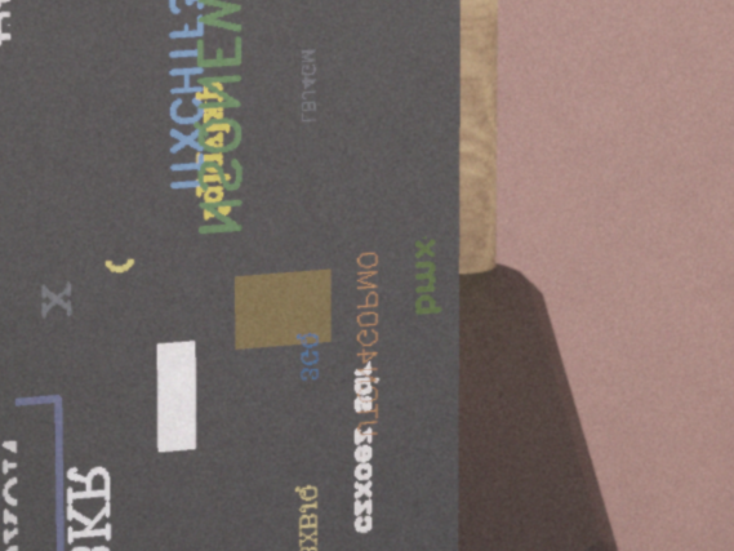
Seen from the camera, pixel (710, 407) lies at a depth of 126 inches.
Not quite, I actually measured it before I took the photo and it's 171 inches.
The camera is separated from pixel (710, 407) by 171 inches.
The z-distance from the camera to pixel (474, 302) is 106 inches.
